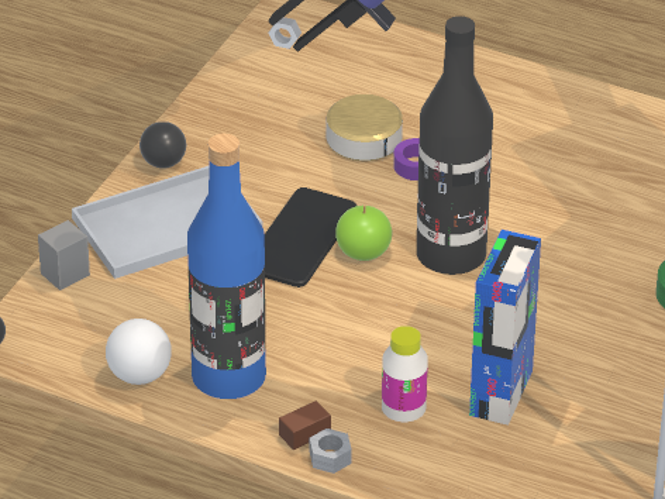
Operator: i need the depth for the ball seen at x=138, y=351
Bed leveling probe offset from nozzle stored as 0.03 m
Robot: 3.09 m
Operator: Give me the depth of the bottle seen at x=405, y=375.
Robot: 3.06 m
